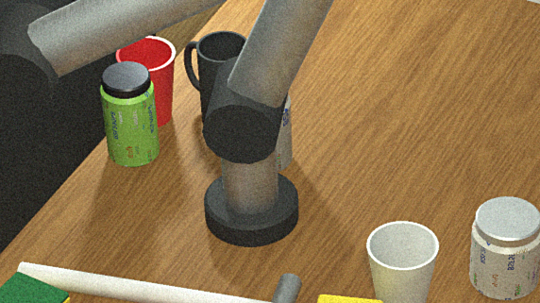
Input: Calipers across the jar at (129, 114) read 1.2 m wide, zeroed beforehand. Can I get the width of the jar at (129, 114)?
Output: About 0.06 m, going by the photo. Is 1.2 m a typo?
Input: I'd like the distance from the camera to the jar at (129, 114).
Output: roughly 2.15 m
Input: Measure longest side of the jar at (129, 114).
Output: roughly 0.13 m
